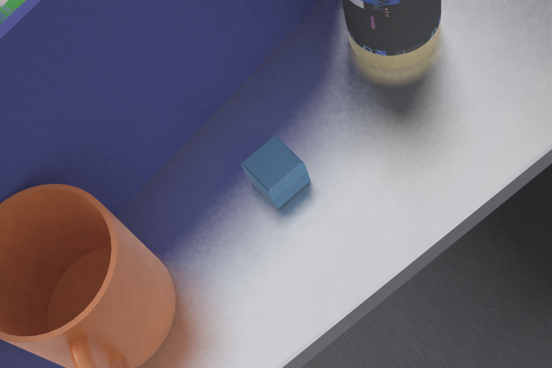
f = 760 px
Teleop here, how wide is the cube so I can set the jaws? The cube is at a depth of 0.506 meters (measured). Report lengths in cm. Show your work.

Depth = 50.6 cm (your figure)
Edges: (256, 188), (295, 154)
Size in pixels = √((295 - 256)² + (188 - 154)²) = 52 px
Physical size = depth × size in pixels / focal length = 50.6 × 52 / 760 = 3.5 cm
